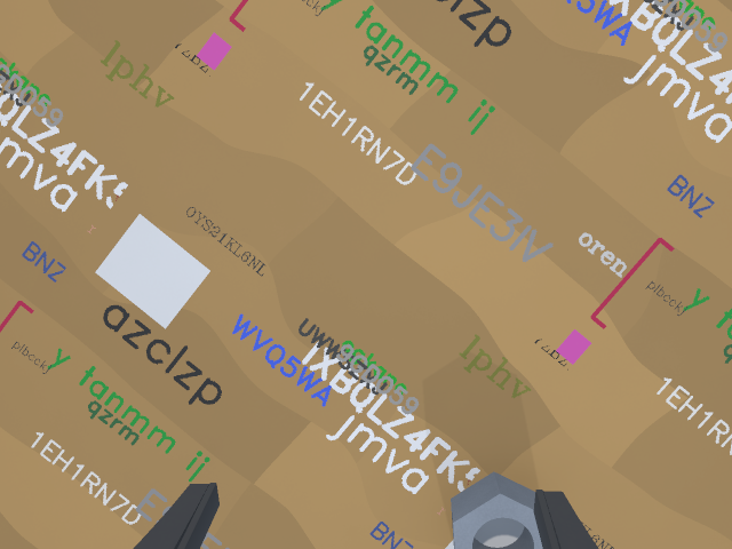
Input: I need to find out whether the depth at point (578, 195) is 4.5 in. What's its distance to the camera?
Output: 7.5 in
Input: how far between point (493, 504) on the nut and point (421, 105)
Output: 5.3 in
